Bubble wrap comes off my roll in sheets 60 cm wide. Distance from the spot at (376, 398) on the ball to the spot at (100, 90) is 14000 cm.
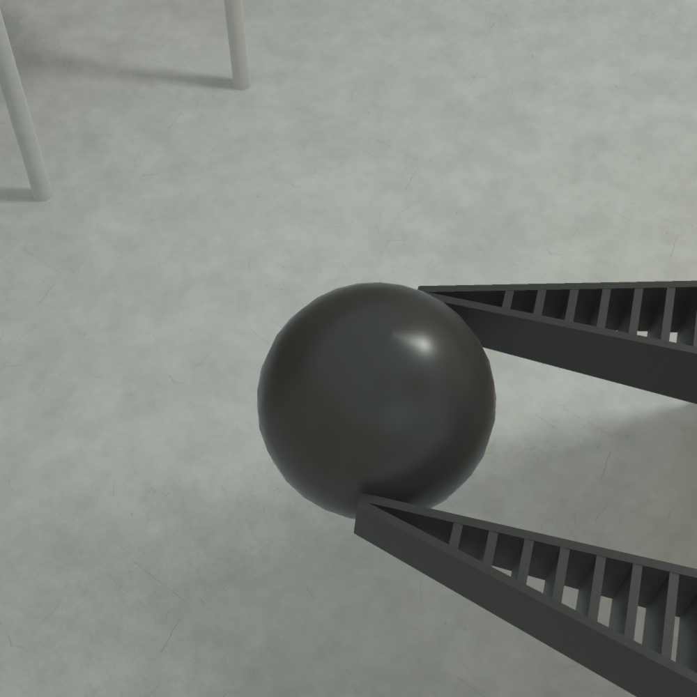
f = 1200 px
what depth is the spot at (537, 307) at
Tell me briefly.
Approximately 34.7 cm.
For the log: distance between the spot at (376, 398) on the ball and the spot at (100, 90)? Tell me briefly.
Roughly 174.8 cm. The 14000 cm figure must have the wrong number or unit.
